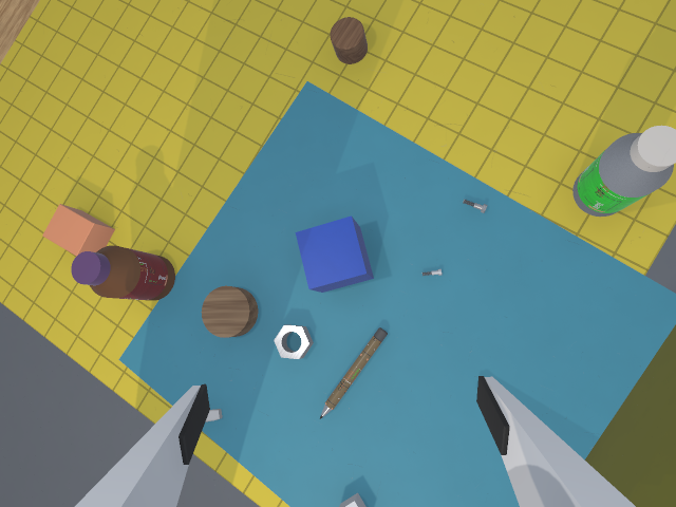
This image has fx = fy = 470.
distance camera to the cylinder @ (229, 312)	47.5 centimeters
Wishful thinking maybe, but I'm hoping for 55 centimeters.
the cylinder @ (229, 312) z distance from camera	47.5 centimeters
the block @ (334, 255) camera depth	43 centimeters
